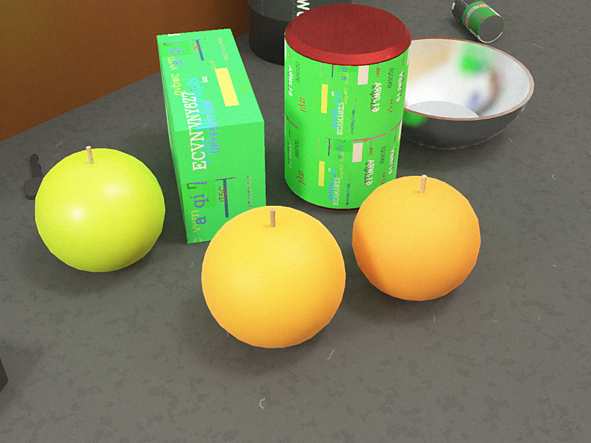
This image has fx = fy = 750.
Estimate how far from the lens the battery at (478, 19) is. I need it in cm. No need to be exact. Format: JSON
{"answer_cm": 65}
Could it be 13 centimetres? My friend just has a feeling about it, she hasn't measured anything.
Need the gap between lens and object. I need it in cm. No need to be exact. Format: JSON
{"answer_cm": 65}
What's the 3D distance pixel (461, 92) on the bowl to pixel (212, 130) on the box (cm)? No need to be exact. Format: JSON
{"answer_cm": 24}
